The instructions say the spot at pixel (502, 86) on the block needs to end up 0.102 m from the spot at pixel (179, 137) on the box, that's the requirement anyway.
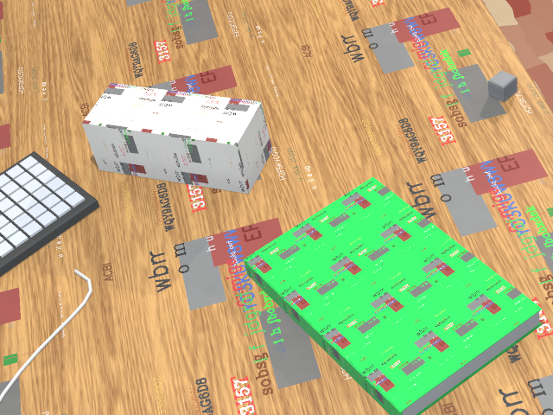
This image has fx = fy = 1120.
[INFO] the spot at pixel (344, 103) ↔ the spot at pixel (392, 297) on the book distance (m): 0.324
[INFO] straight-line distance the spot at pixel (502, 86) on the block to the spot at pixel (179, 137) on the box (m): 0.362
